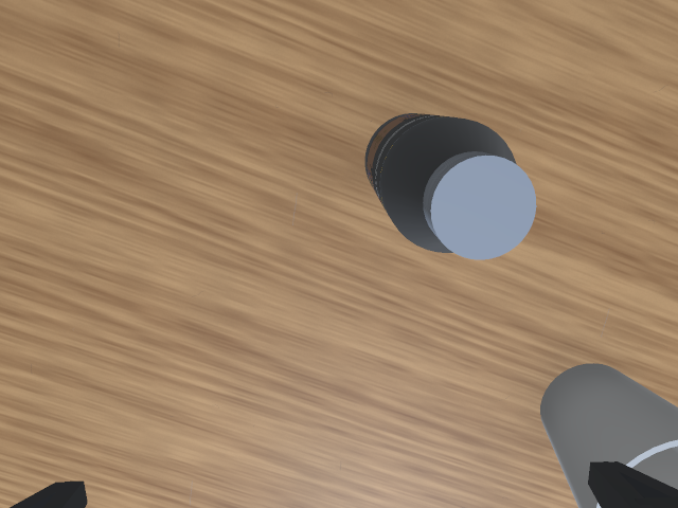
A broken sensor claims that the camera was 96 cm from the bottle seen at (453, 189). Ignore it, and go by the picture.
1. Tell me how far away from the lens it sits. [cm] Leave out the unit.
15.7
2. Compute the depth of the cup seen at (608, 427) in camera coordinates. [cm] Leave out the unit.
25.9
